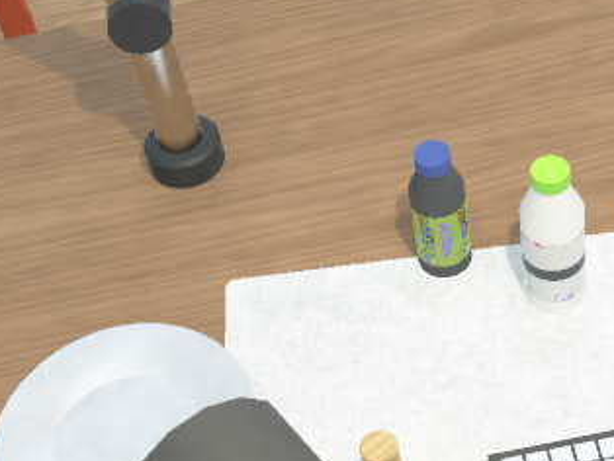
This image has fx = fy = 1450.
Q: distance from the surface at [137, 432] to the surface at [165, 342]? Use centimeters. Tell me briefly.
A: About 8.6 cm, straight-line.
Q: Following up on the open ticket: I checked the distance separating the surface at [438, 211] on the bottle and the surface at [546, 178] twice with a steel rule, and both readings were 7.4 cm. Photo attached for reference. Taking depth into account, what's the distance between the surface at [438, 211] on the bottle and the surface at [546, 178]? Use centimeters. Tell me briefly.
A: Using the given value, 7.4 cm.
